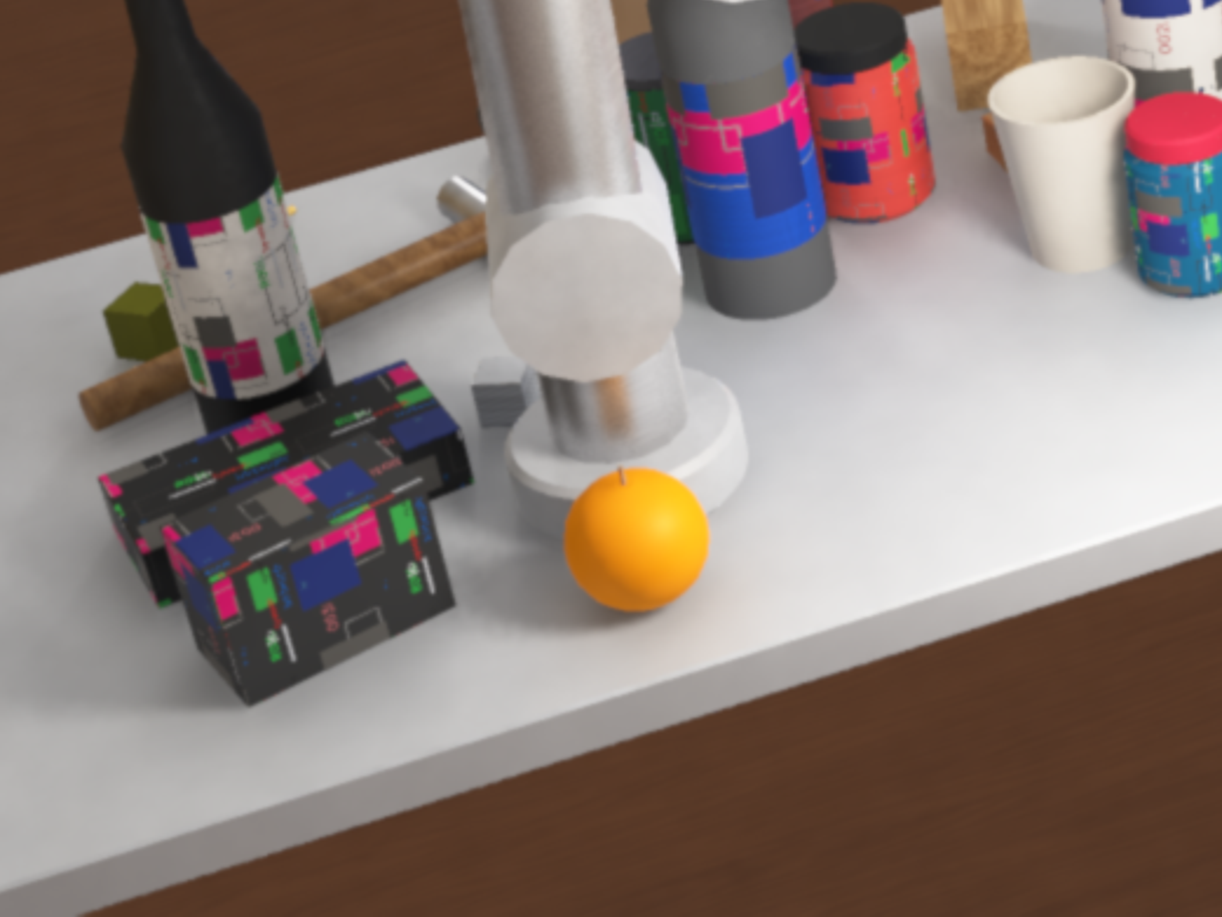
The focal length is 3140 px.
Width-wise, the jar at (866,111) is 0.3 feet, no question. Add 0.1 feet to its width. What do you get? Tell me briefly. It works out to 0.4 feet.
